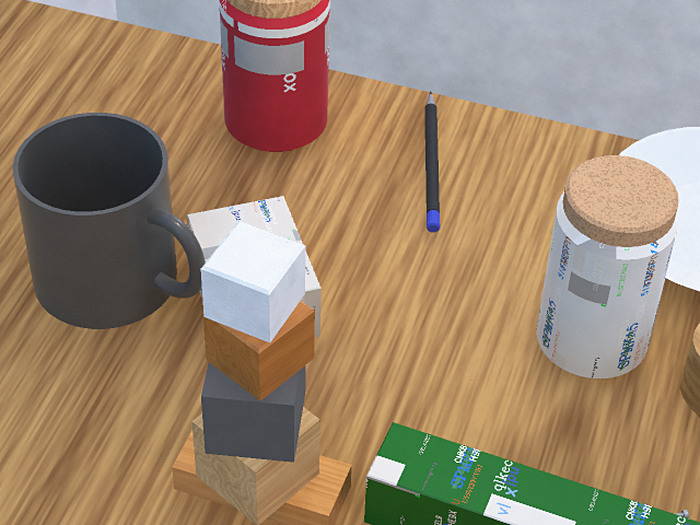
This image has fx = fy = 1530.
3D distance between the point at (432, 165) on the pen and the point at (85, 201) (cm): 23.5
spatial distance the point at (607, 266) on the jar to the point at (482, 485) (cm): 14.2
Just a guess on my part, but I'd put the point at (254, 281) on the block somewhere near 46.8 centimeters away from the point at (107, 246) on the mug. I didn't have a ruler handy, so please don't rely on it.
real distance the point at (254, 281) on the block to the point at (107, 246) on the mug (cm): 20.7
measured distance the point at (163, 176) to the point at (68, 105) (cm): 22.2
